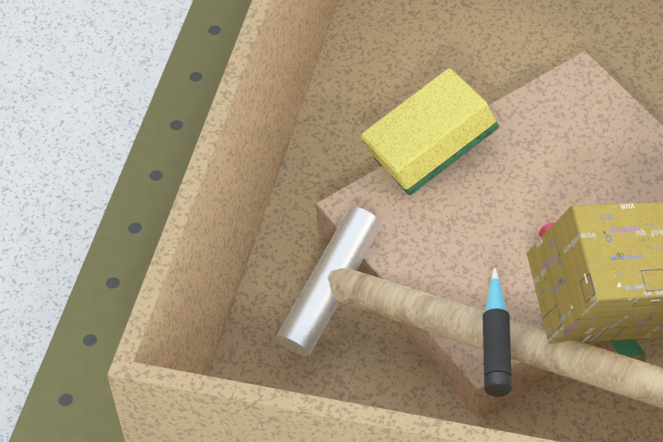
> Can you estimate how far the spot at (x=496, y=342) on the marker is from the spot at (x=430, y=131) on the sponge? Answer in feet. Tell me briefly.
0.7 feet
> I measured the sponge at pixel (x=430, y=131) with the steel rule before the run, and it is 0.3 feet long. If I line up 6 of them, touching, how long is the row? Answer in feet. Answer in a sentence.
Going by the figure you gave, it's 1.8 feet.
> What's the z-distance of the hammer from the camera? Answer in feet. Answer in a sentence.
The depth is 4.5 feet.
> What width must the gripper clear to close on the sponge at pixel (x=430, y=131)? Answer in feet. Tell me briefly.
0.2 feet wide.
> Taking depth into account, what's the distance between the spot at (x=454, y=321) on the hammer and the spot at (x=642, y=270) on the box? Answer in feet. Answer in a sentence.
I get 0.5 feet.
